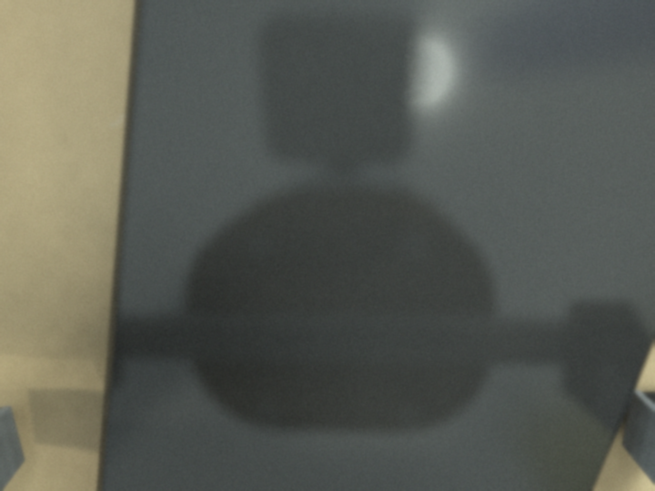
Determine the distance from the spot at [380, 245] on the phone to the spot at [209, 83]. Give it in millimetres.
29

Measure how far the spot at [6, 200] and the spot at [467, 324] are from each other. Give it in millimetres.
69

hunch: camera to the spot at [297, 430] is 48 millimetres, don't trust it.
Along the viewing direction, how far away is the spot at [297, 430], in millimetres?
74

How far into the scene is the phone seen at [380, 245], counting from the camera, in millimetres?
66

